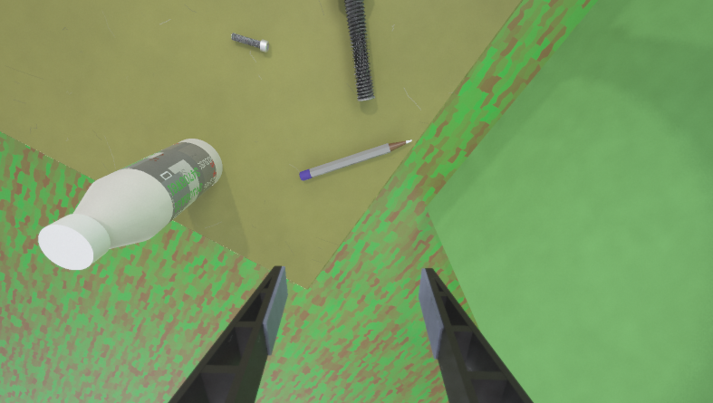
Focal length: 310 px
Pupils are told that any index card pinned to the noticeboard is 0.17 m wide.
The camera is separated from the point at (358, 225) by 1.055 m.
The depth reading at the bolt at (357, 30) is 0.242 m.
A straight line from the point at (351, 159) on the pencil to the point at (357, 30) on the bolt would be 0.109 m long.
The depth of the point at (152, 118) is 0.289 m.
